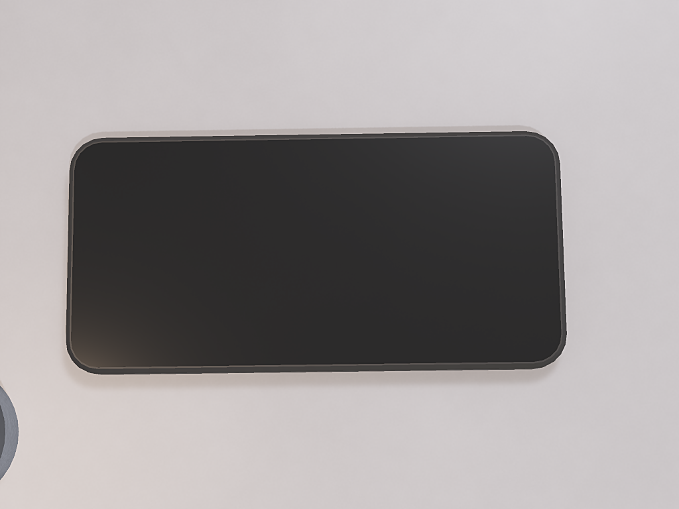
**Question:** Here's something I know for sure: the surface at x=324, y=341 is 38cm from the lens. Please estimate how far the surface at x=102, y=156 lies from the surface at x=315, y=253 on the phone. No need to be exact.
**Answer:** 7cm

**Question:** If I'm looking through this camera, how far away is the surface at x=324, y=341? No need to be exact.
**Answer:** 38cm

